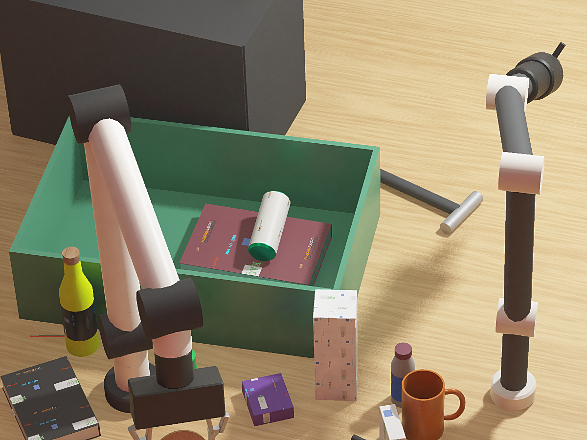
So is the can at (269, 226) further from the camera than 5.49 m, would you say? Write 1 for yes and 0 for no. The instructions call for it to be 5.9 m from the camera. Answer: 0
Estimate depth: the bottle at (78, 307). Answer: The depth of the bottle at (78, 307) is 4.06 m.
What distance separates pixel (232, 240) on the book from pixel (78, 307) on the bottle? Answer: The vector from pixel (232, 240) on the book to pixel (78, 307) on the bottle has a length of 0.38 m.
